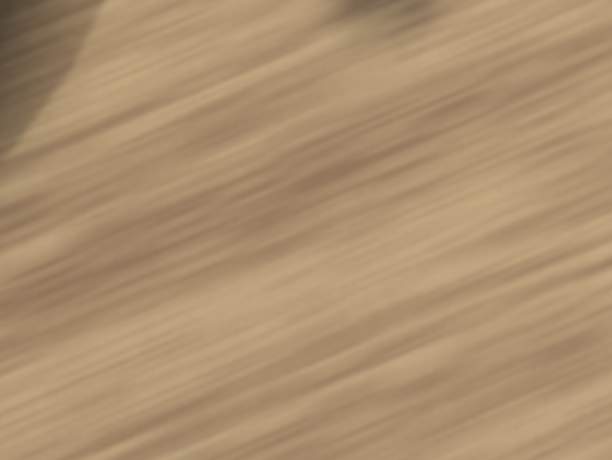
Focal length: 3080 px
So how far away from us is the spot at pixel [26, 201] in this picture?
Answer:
15 in
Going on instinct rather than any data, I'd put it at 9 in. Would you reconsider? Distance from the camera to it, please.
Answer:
15 in
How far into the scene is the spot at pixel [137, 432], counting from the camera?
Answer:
14 in
